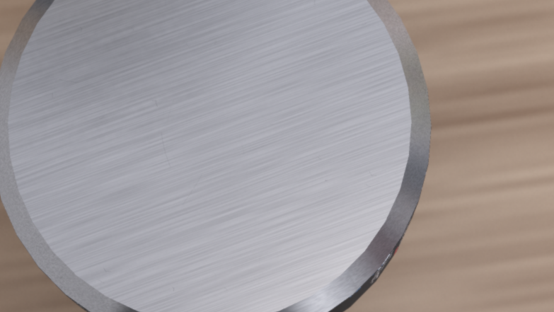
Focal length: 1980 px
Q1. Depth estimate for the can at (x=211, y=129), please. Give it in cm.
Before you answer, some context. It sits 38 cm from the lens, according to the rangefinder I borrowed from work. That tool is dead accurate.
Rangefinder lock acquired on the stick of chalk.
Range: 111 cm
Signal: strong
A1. 38 cm

